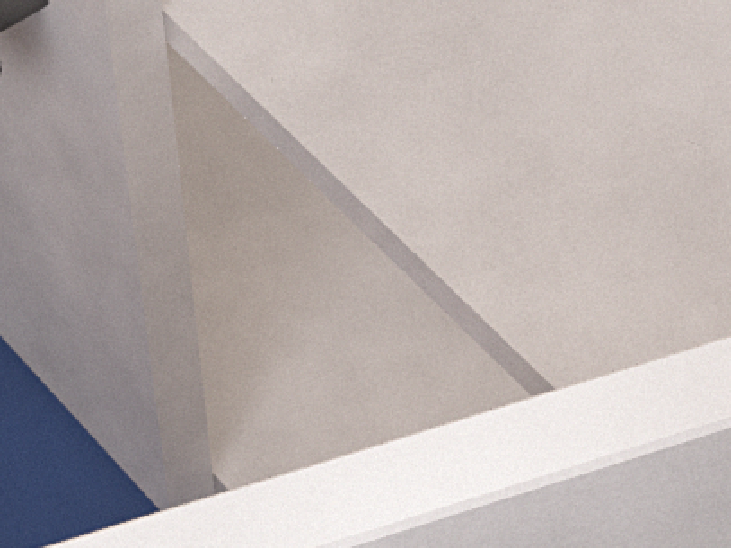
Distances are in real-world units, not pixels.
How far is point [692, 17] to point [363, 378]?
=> approximately 194 mm
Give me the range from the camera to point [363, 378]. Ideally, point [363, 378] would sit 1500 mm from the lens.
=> approximately 883 mm
